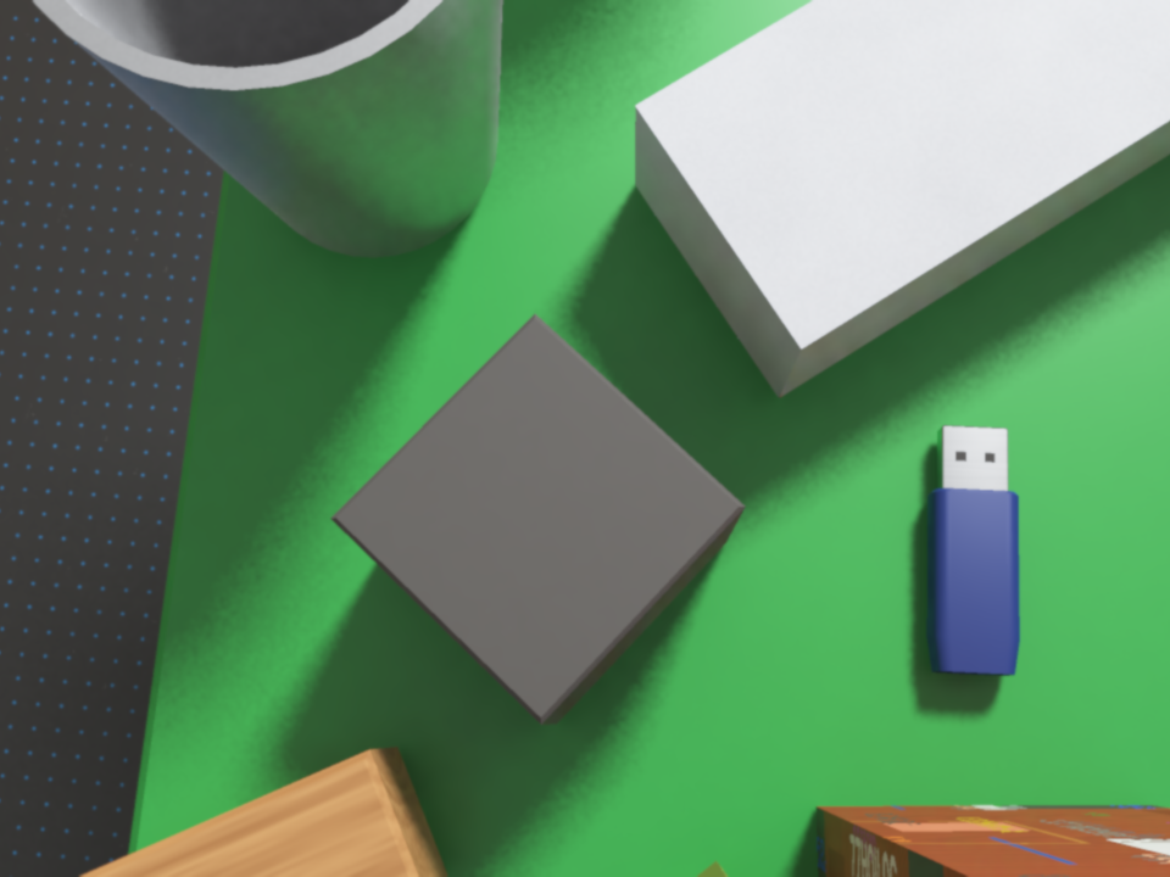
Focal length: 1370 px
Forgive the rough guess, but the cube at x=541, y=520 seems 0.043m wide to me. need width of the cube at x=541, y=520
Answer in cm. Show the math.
Depth ≈ 21.2 cm
Edge pixels: (435, 413), (650, 623)
Size in the image = √((650 − 435)² + (623 − 413)²) = 301 px
Real size = depth × size in the image ÷ focal length = 21.2 × 301 ÷ 1370 = 4.7 cm
